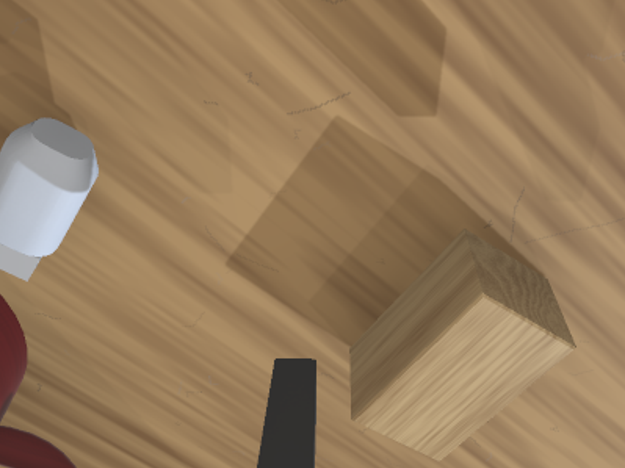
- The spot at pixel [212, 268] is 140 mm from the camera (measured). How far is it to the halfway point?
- That comes to 70 mm.
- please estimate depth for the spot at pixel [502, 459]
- 171 mm.
